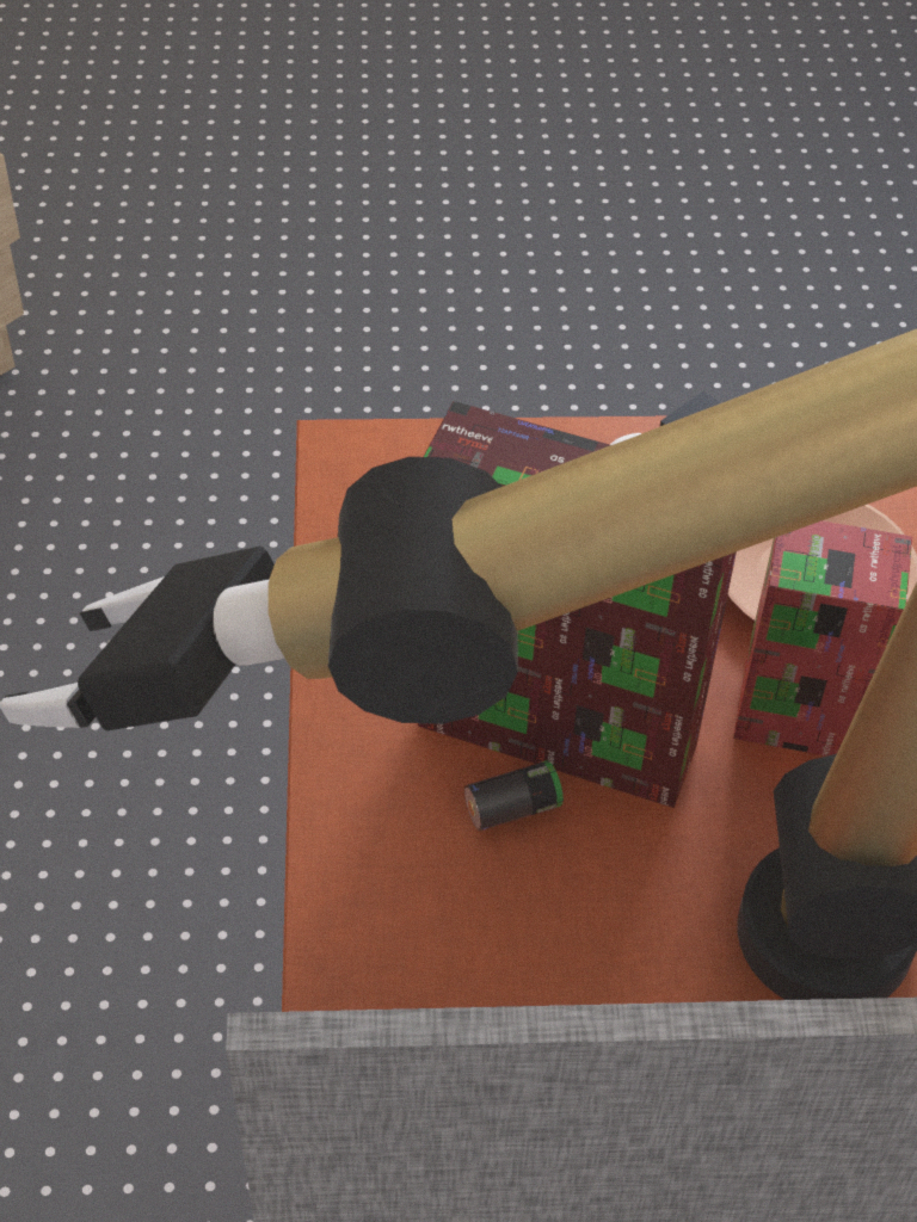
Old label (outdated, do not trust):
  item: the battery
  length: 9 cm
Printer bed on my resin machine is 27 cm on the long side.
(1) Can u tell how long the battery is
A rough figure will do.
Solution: Approximately 7 cm.
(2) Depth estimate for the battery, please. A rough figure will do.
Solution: Approximately 128 cm.
